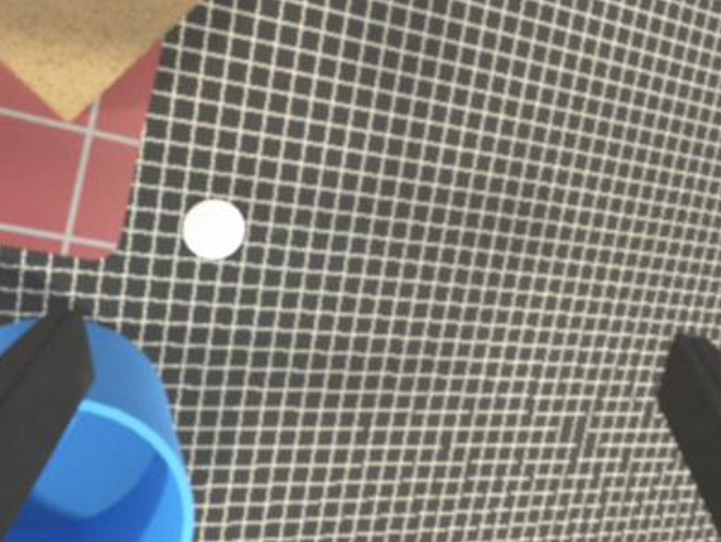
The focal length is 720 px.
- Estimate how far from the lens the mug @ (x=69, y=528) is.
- Roughly 29.9 cm.
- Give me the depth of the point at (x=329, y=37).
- About 29.6 cm from the camera.
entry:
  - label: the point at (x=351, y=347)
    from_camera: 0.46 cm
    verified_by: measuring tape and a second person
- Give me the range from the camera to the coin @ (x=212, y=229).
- That's 29.6 cm.
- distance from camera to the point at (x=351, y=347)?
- That 0.46 cm doesn't fit this picture. I'd estimate 33.2 cm.
